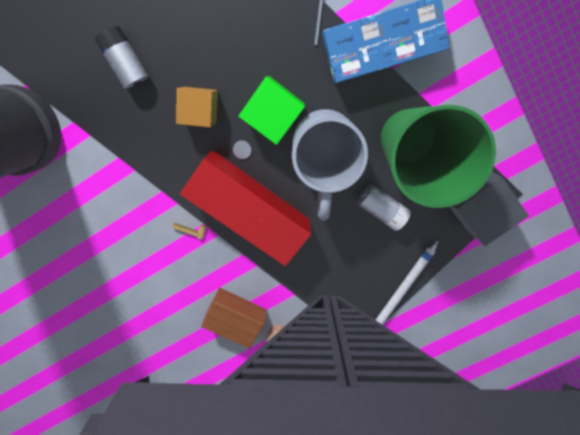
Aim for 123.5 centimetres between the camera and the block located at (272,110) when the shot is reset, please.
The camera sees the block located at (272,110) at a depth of 40.3 centimetres.
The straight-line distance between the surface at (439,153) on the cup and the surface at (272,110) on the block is 16.9 centimetres.
